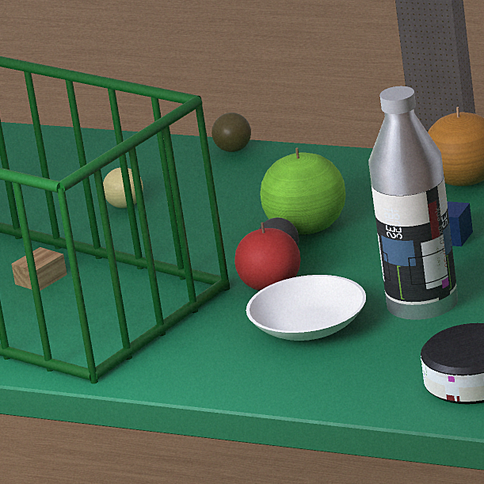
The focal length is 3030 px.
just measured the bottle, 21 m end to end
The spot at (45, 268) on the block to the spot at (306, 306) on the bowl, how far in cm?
About 27 cm.
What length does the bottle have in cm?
21 m can't be right. It looks like about 21 cm.
